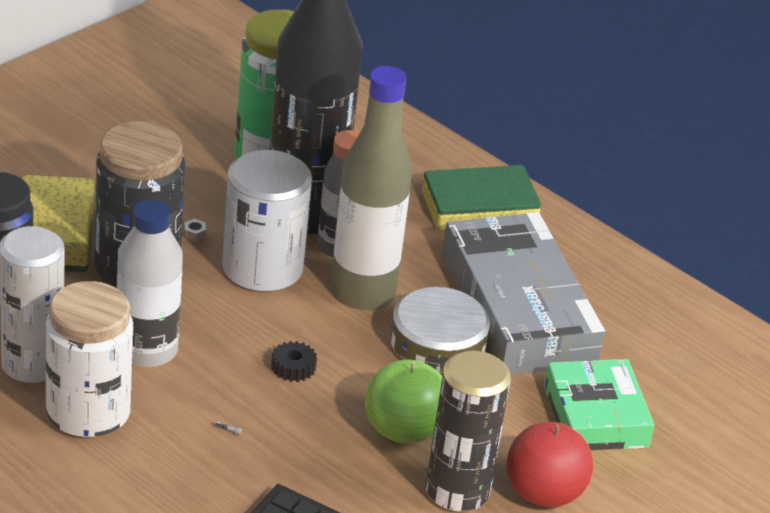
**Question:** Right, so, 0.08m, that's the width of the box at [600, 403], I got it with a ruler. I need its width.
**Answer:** 0.08m

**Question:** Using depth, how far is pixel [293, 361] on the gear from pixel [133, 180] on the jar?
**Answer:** Roughly 0.21m

